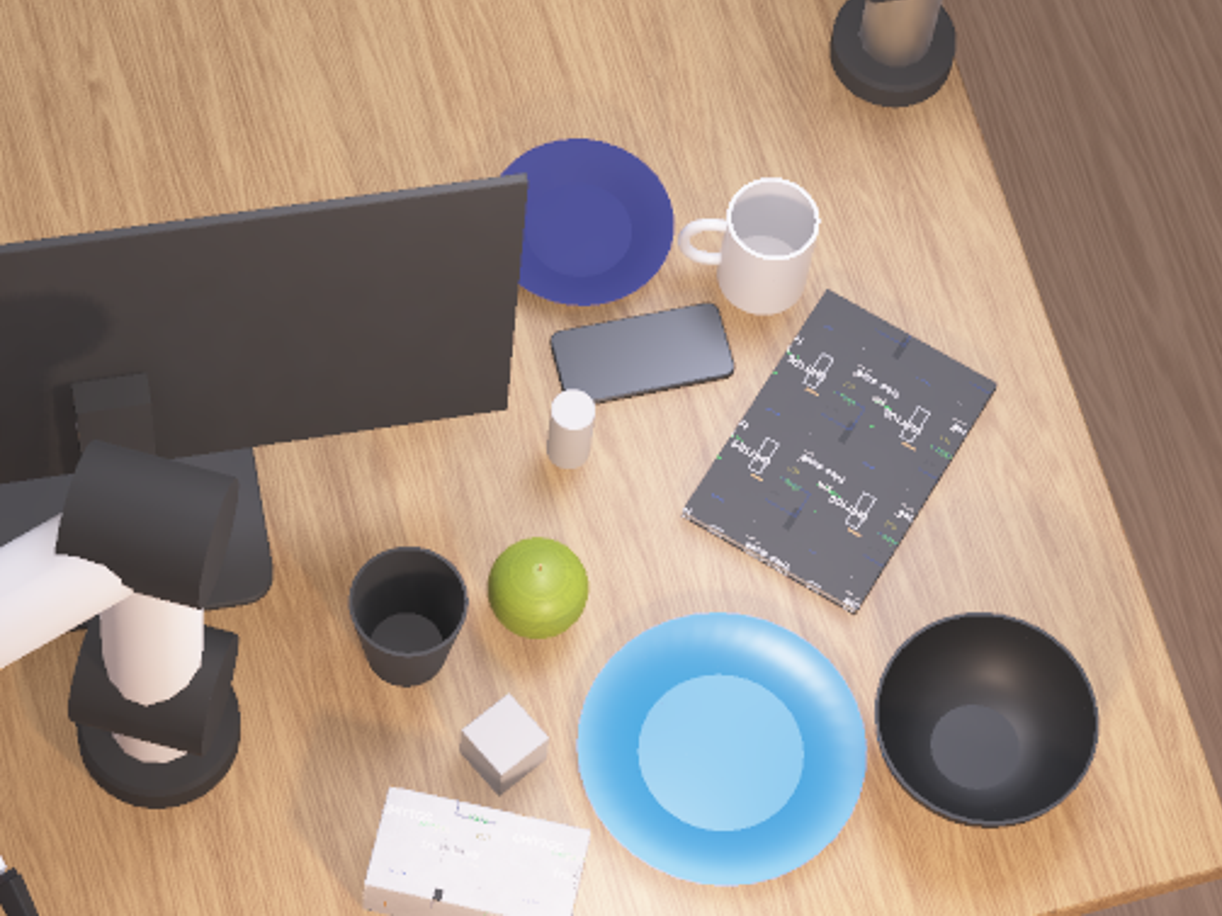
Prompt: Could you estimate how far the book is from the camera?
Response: ~337 cm

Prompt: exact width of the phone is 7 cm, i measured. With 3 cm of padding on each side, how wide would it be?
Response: 13 cm

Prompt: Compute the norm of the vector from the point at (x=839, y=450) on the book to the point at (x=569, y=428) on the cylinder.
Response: ~24 cm

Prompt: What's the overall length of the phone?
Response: ~15 cm

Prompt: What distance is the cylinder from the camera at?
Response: ~340 cm

